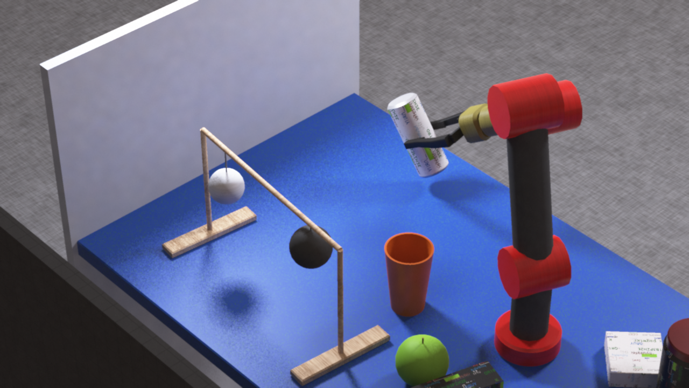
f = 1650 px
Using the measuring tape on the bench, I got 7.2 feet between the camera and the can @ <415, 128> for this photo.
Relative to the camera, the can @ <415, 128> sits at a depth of 7.2 feet.
